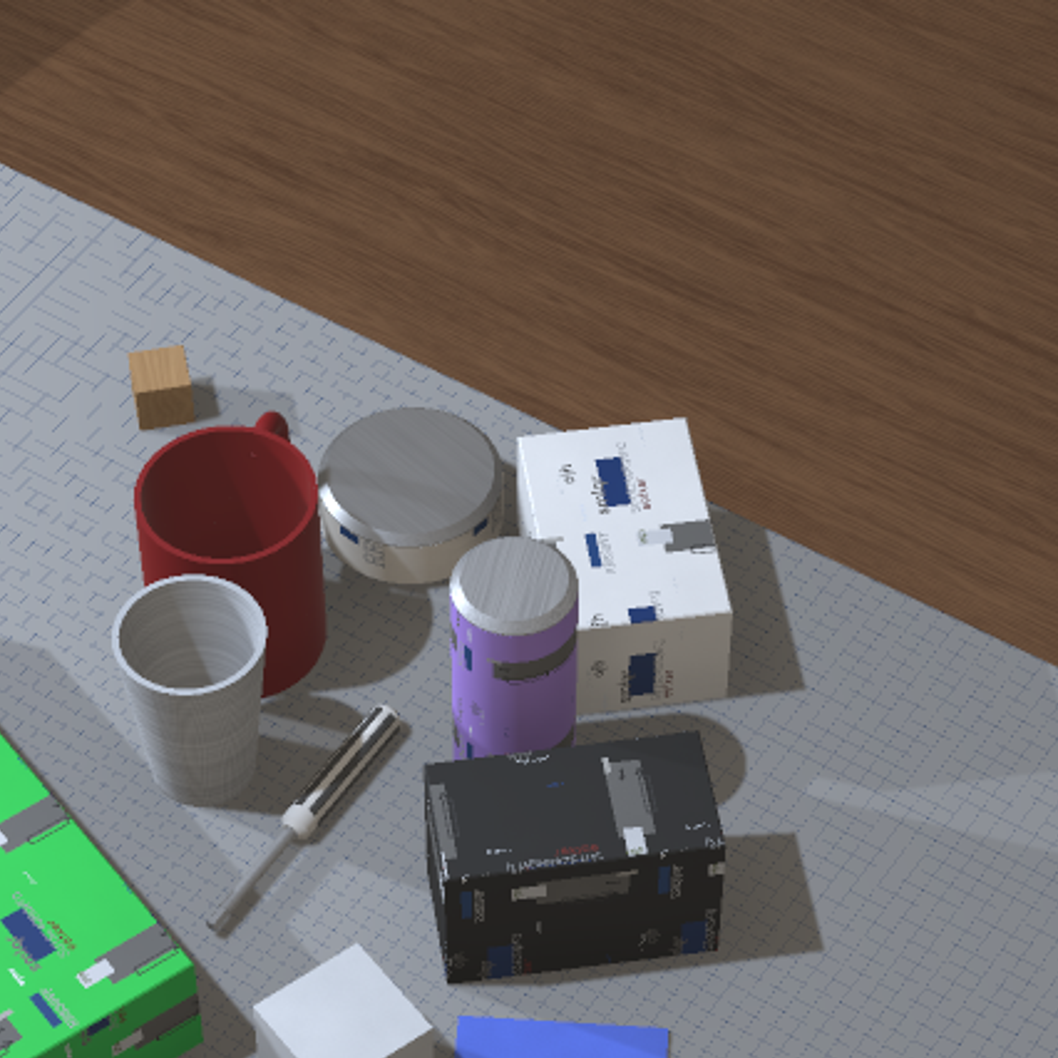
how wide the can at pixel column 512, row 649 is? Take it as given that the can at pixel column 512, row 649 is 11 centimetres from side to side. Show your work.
True span ~ 11.0 cm (as stated)
Answer: 11.0 cm
